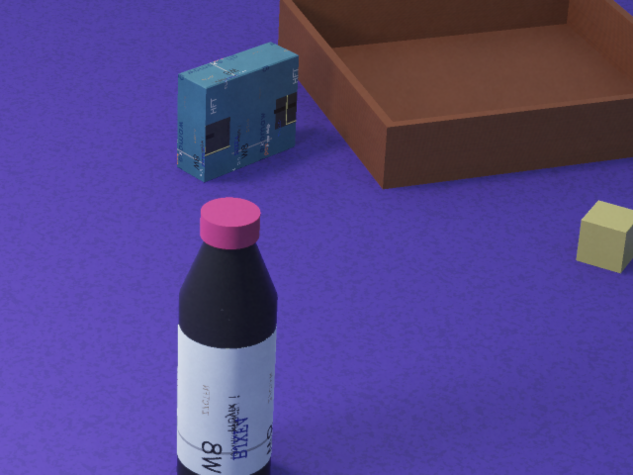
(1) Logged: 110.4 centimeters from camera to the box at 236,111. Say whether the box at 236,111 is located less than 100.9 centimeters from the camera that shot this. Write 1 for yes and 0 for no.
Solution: 0
